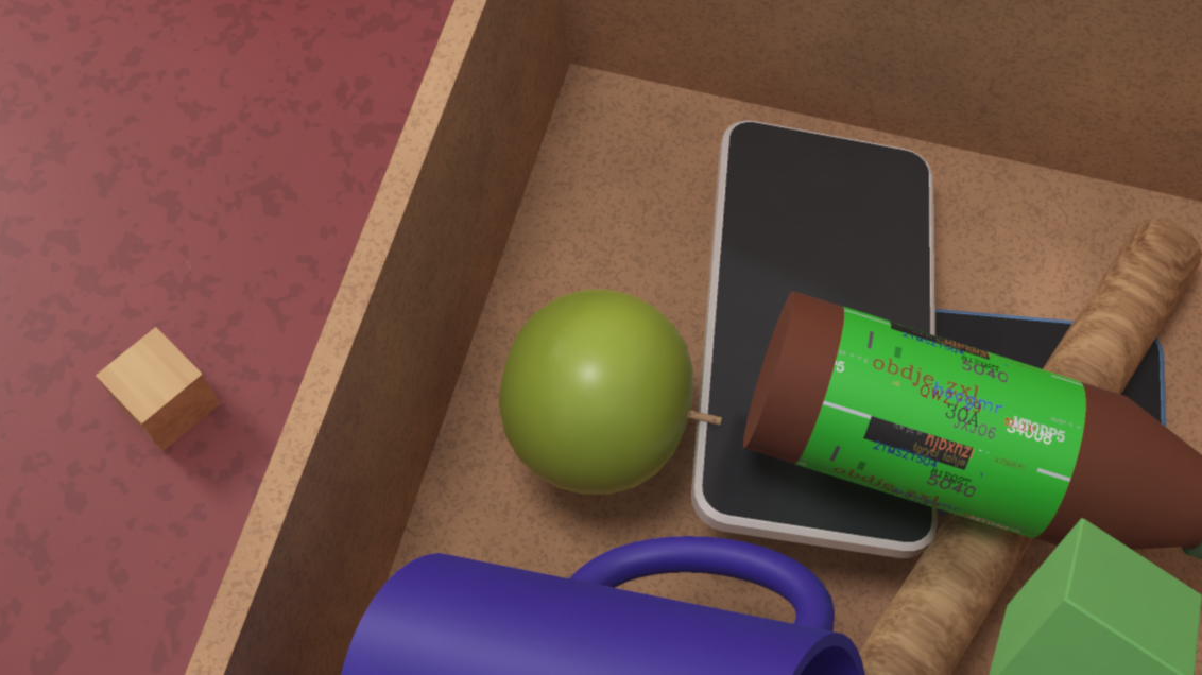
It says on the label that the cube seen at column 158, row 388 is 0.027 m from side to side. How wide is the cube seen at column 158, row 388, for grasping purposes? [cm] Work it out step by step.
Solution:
Actual size = 2.7 cm (as stated)
So the width is 2.7 cm.
